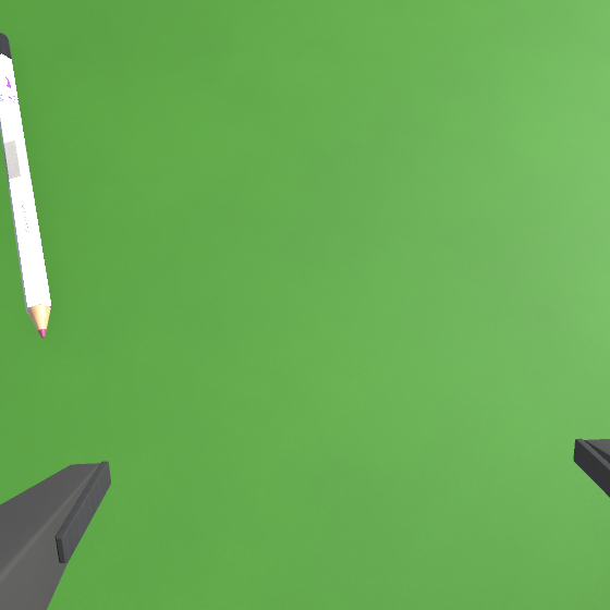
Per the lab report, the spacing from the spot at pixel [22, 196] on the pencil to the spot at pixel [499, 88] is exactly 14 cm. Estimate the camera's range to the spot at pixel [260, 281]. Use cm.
14.6 cm
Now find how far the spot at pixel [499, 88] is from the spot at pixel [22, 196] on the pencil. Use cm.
14 cm
